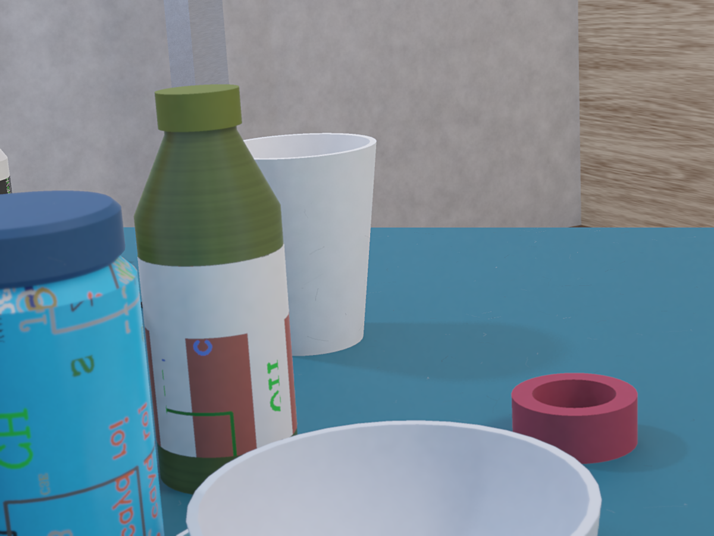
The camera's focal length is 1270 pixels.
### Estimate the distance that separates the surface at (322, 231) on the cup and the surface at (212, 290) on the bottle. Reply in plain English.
It comes to 15.8 centimeters.

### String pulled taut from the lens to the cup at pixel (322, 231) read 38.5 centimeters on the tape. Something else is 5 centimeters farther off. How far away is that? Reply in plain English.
That would be 43.5 centimeters.

